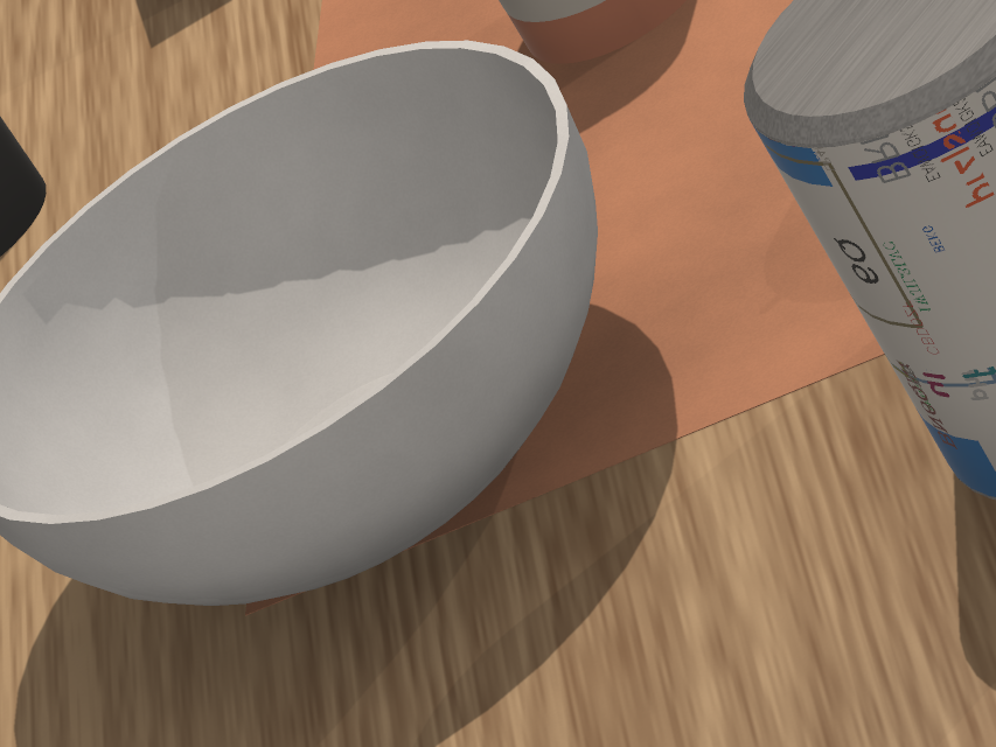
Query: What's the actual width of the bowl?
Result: The bowl measures 16.6 cm across.
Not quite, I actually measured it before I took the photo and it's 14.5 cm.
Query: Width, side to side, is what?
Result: The bowl has a width of 14.5 cm.
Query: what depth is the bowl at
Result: The bowl has a depth from the camera of 100.8 cm.
